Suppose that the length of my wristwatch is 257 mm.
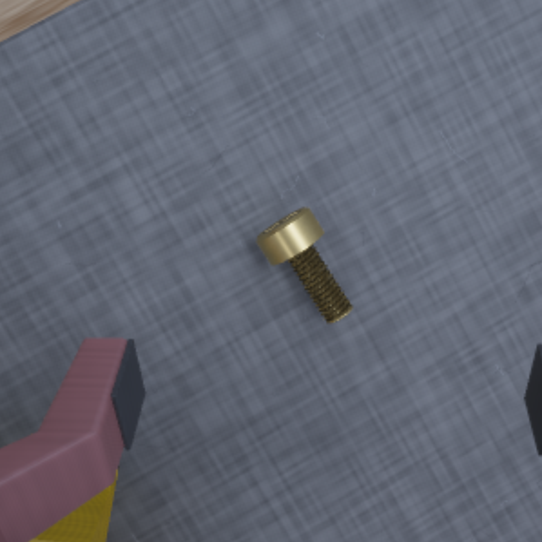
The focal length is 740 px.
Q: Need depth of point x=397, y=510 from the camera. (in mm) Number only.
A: 297
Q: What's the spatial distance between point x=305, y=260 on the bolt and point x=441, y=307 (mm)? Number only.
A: 61
